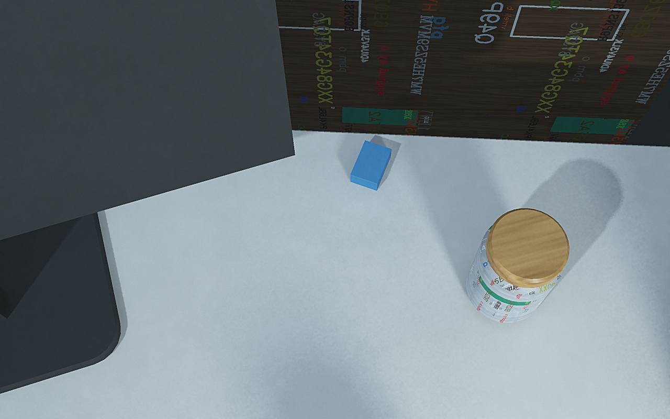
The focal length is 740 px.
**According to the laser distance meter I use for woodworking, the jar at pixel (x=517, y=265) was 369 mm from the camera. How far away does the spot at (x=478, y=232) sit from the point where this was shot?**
That's 453 mm.

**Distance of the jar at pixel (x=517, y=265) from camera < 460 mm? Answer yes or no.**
Yes

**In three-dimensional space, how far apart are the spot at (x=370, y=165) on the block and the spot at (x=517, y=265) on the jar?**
It comes to 128 mm.

